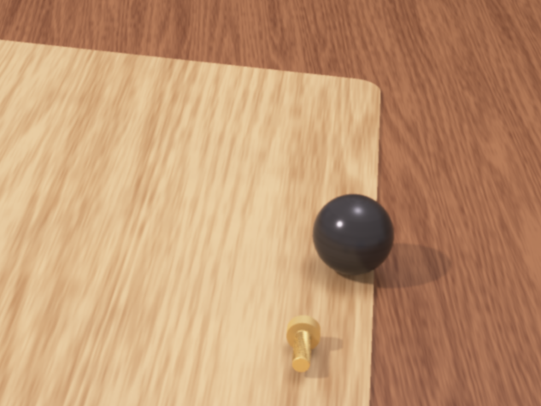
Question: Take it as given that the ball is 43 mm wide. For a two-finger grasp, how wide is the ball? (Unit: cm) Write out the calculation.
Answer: Actual span = 4.3 cm (given)
There's nothing to calculate: the width is 4.3 cm.
